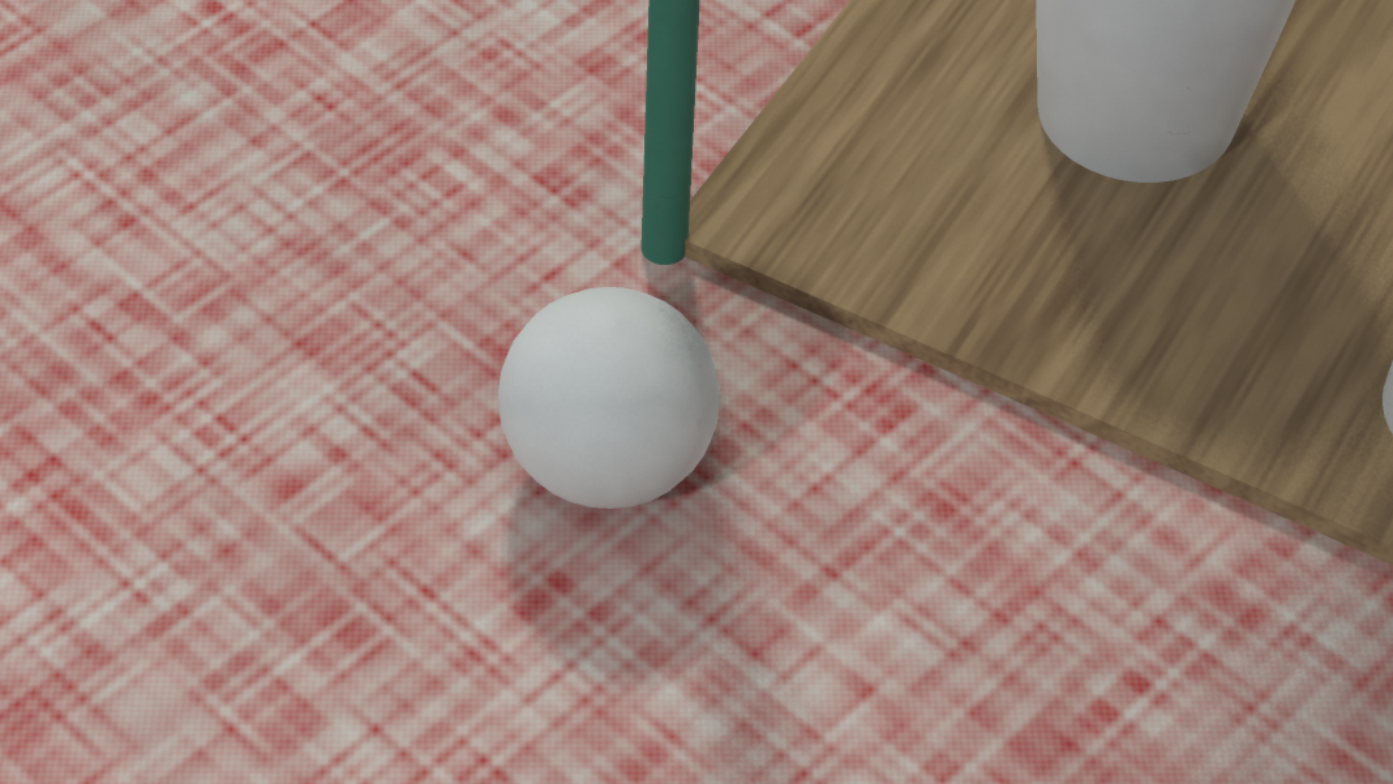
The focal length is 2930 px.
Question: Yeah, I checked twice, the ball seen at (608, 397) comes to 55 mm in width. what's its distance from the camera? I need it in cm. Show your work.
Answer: True size = 5.5 cm (as stated)
Opposite edges: (498, 397), (718, 397)
Apparent size = 718 - 498 = 220 px
Depth = focal length * true size / apparent size = 2930 * 5.5 / 220 = 73.2 cm
